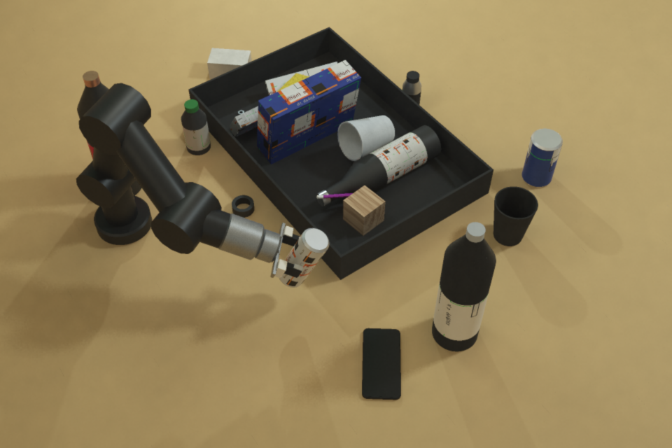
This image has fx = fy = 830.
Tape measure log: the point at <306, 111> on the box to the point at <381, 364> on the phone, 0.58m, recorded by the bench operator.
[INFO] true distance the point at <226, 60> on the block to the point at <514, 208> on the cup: 0.8m.
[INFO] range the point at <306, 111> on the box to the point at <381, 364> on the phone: 0.58m.
